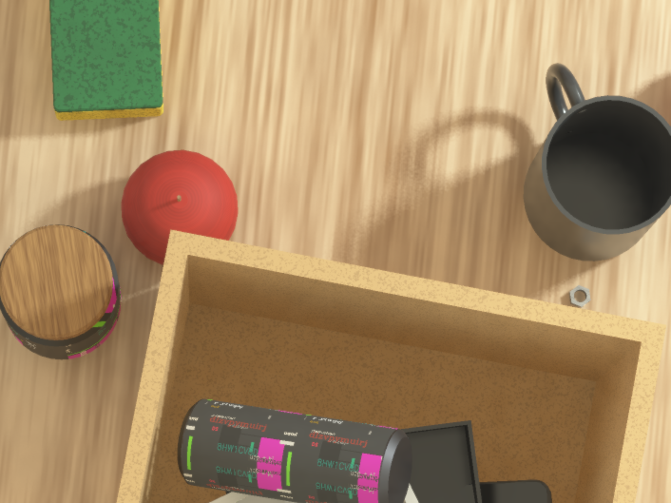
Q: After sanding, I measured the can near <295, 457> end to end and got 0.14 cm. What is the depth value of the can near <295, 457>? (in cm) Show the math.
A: 0.14 cm can't be right, so I'll go by the picture.
True span ≈ 14.0 cm
Edge pixels: (178, 438), (410, 476)
Span in the image = √((410 - 178)² + (476 - 438)²) = 235 px
Focal length ≈ 3120 px
Distance = focal length × true span / span in the image = 3120 × 14.0 / 235 = 185.9 cm
